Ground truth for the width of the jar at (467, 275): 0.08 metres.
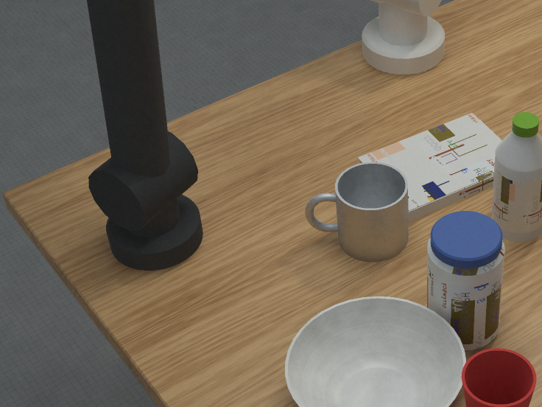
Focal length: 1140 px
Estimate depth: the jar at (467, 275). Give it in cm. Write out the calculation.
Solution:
Real size ≈ 8.0 cm, as given
Opposite edges: (427, 280), (502, 280)
Apparent size = 502 - 427 = 75 px
Depth = focal length * real size / apparent size = 1140 * 8.0 / 75 = 121.6 cm
